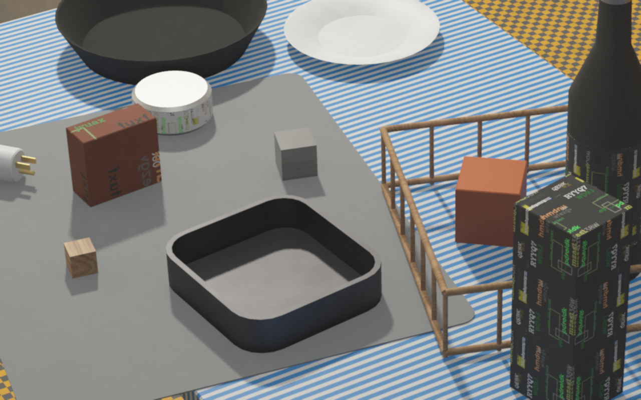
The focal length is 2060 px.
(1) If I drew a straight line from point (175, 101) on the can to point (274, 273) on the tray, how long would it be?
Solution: 0.3 meters.
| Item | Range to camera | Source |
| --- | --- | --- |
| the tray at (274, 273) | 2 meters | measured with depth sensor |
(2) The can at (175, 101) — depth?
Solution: 2.22 meters.
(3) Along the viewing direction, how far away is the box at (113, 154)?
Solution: 2.1 meters.
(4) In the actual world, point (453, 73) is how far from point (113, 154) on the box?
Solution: 0.44 meters.
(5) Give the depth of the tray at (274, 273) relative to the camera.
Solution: 2 meters.
